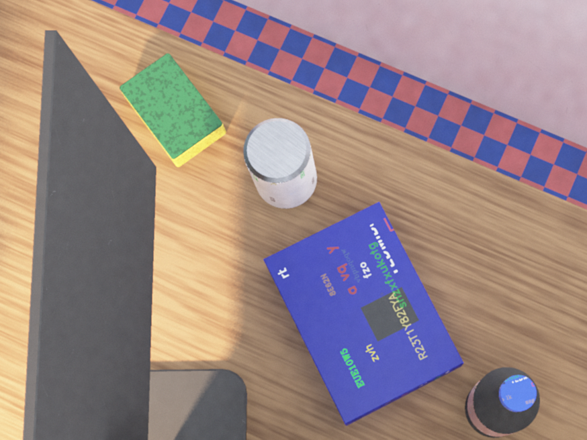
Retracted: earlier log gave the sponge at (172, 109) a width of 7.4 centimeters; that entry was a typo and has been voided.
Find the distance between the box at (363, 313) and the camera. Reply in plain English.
The scene depth at the box at (363, 313) is 121.3 centimeters.
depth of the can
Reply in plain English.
The range from the camera to the can is 116.4 centimeters.
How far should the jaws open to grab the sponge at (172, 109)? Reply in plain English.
The width across the sponge at (172, 109) works out to 6.4 centimeters.
